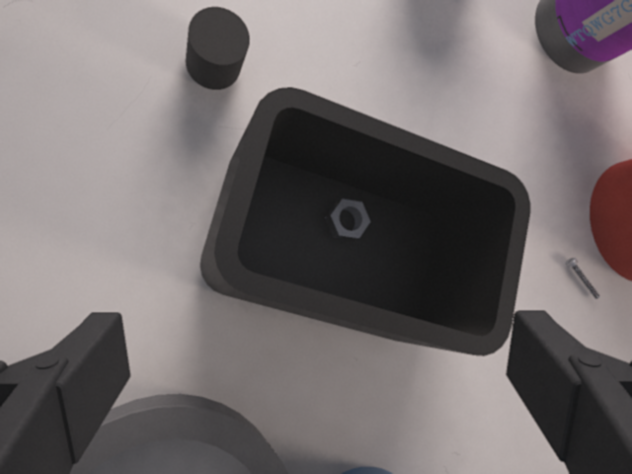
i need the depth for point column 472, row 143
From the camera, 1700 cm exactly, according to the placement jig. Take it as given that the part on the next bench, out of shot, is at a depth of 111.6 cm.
Roughly 24.8 cm. The 1700 cm figure must have the wrong number or unit.
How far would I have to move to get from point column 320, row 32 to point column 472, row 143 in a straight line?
About 9.4 cm apart.
